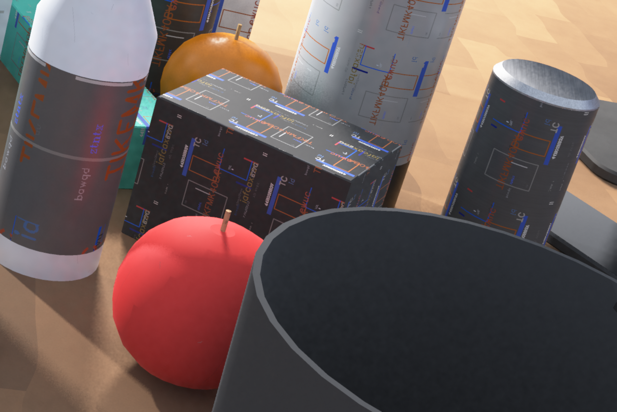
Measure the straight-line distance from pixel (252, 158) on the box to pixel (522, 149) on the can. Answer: 17.7 centimeters.
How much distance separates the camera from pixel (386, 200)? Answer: 92.3 centimeters.
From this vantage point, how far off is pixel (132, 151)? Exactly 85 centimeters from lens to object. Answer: 85 centimeters.
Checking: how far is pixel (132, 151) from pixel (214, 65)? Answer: 9.3 centimeters.
